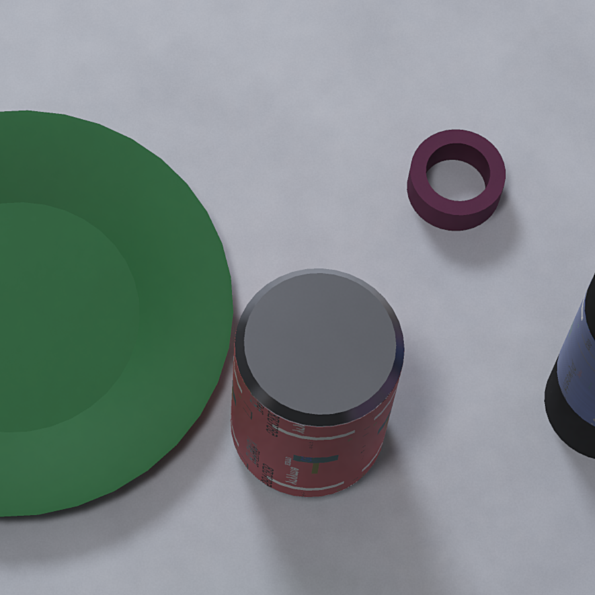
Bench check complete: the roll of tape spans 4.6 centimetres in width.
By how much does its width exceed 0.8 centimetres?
3.8 centimetres
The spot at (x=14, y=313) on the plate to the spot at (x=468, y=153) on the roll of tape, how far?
24 centimetres
